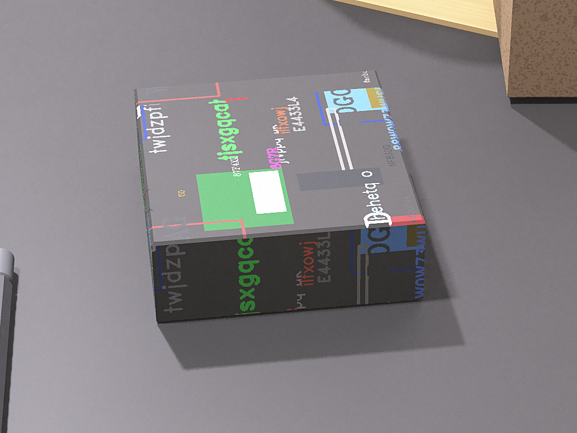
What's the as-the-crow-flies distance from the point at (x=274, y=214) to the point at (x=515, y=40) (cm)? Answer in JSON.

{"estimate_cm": 13}

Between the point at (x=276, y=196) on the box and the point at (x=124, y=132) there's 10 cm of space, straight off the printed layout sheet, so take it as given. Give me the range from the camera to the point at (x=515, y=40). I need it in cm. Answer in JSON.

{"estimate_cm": 63}

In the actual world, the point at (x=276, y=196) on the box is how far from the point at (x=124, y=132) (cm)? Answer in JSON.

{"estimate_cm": 10}

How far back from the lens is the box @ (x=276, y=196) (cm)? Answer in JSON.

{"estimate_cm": 55}

